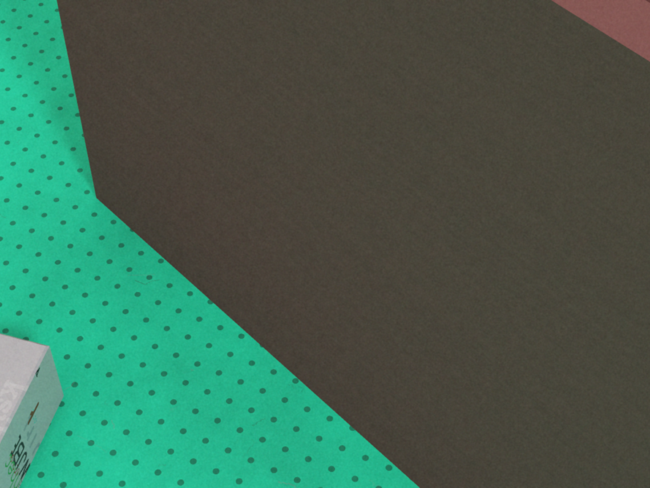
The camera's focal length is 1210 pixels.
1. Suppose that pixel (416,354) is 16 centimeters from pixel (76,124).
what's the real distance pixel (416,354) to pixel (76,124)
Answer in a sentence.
The distance from pixel (416,354) to pixel (76,124) is 16 centimeters.
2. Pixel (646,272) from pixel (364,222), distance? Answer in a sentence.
Between pixel (646,272) and pixel (364,222), the distance is 7.1 centimeters.
